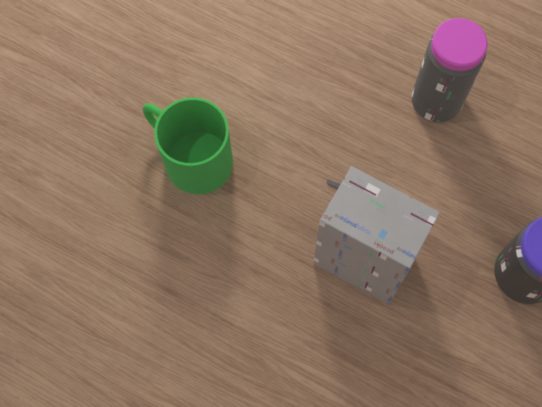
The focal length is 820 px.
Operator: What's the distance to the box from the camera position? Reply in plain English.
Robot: It's about 816 millimeters away.
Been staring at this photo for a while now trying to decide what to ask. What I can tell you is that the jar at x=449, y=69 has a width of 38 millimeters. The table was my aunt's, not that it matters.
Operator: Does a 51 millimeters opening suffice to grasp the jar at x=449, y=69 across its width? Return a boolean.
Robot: True
